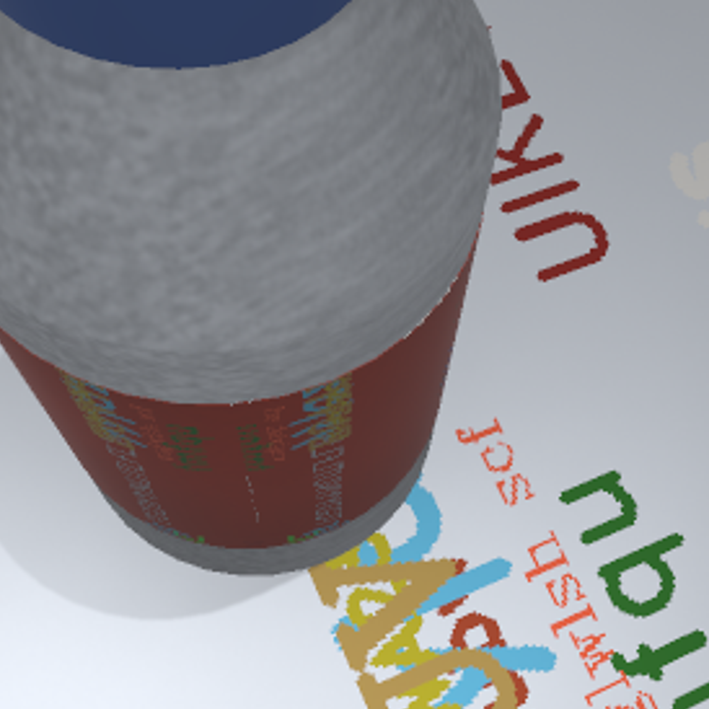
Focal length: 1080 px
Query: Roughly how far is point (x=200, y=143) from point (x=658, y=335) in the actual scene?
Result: 11.1cm
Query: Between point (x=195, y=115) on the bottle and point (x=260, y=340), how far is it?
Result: 1.8cm
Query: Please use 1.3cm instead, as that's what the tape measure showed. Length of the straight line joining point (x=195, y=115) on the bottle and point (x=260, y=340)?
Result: 1.3cm
